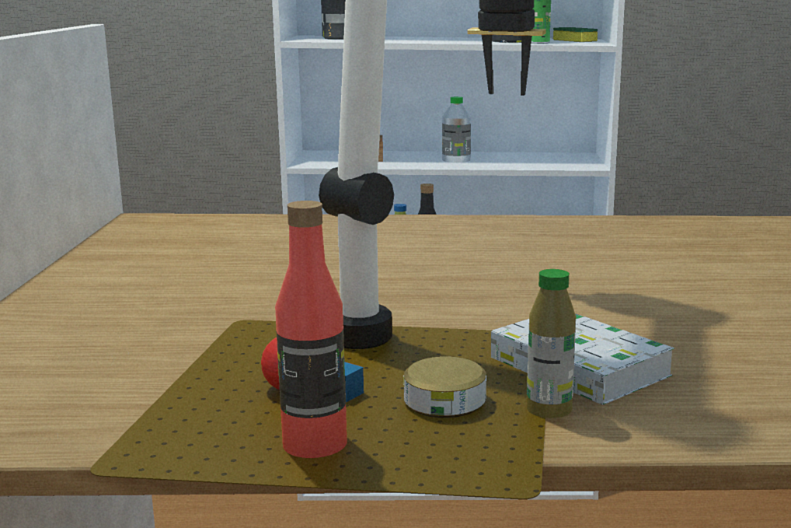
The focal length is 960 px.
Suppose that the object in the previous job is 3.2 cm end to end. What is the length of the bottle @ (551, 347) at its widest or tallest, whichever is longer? 15.1 cm
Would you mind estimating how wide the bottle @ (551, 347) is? 4.5 cm
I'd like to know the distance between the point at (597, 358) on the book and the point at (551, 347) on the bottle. 10.6 cm
